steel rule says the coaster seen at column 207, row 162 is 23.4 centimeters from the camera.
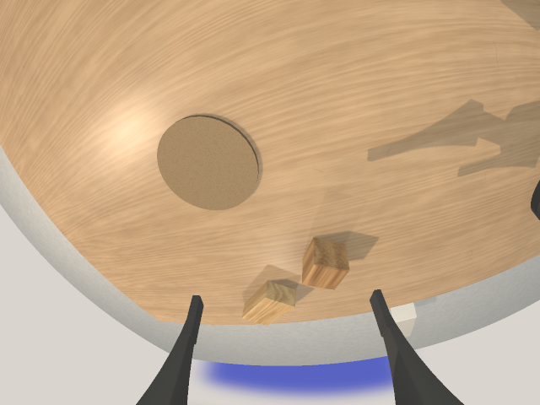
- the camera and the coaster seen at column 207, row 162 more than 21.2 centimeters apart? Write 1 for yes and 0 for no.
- 1
